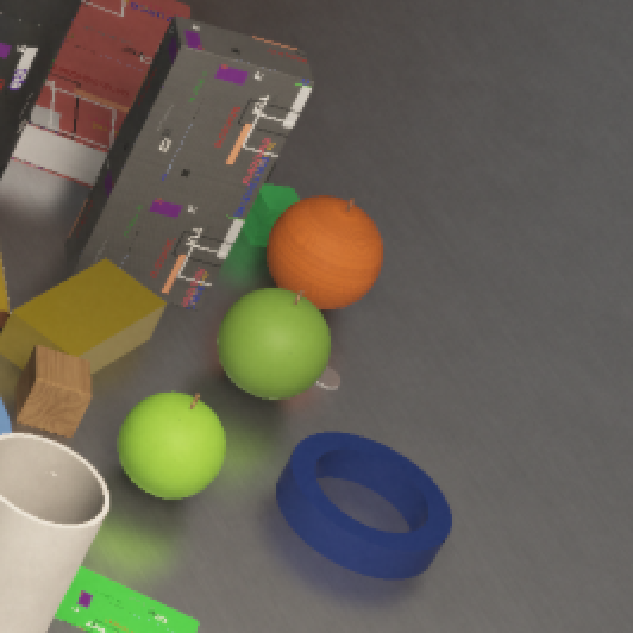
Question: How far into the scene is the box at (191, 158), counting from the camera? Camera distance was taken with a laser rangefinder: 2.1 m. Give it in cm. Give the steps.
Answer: Depth ~ 210.0 cm (as stated)
There's nothing to calculate: the depth is 210.0 cm.
